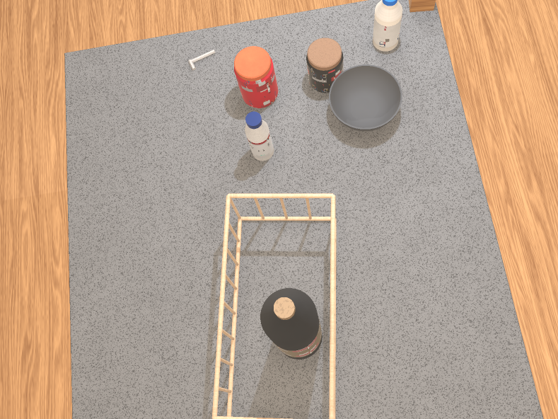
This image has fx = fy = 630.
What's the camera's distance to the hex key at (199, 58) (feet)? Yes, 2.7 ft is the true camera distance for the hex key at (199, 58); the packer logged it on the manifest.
2.7 ft

